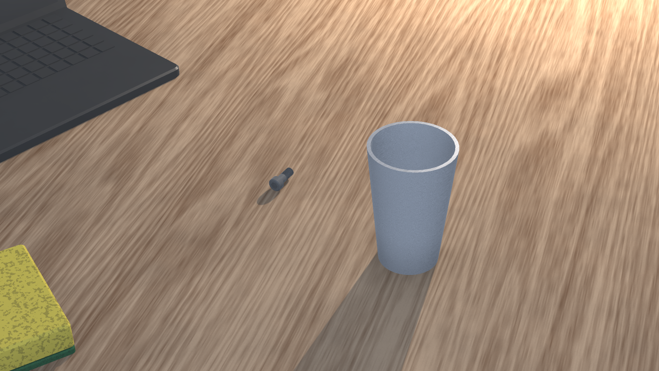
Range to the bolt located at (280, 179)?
About 0.966 meters.

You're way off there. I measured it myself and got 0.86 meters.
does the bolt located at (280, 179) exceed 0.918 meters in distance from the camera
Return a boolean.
False

